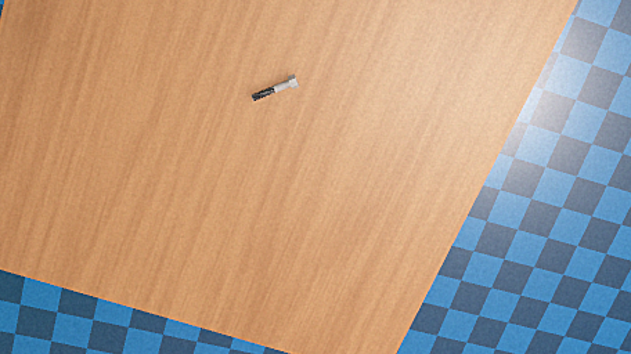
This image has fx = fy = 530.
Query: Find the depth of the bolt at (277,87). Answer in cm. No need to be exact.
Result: Roughly 34 centimeters.
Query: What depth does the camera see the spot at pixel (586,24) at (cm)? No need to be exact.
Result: Approximately 34 centimeters.
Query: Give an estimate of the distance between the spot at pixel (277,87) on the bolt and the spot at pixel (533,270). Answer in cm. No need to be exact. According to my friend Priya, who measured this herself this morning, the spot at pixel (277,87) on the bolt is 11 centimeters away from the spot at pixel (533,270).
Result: Straight line: 11 centimeters.
